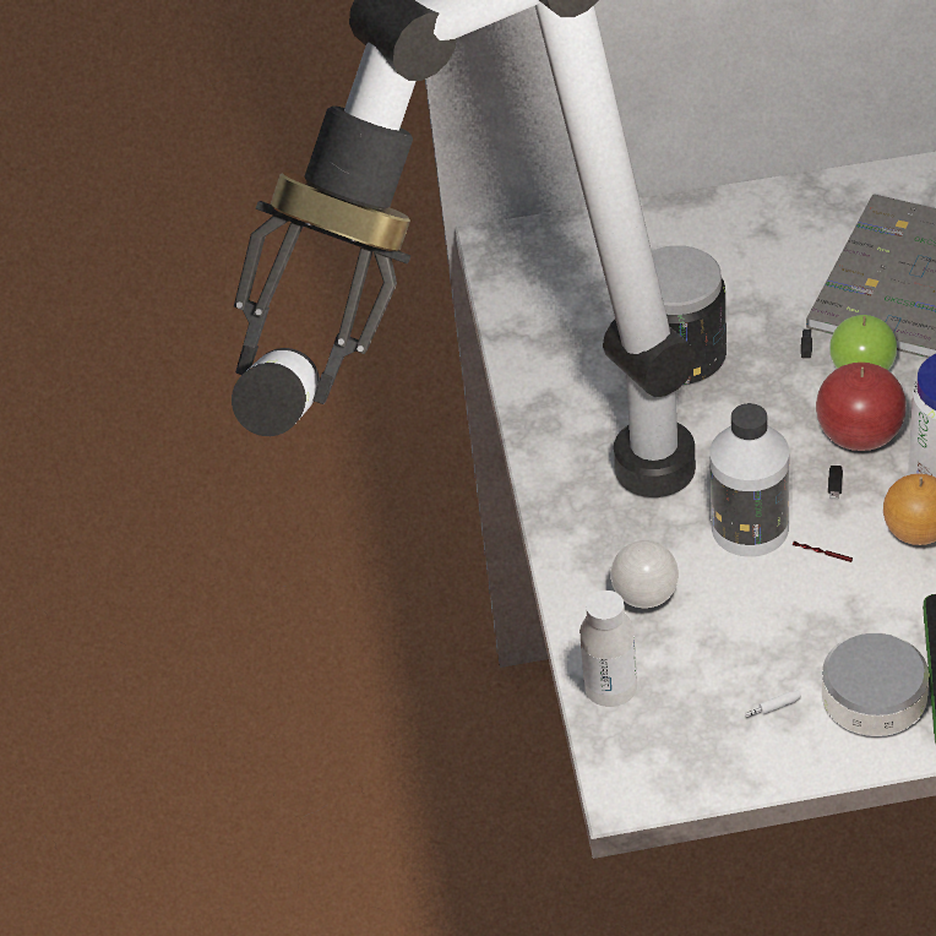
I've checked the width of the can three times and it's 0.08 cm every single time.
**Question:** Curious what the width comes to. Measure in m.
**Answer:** Roughly 0.08 m. The 0.08 cm figure must have the wrong number or unit.

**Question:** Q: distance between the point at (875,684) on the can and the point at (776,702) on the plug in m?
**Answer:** 0.08 m.

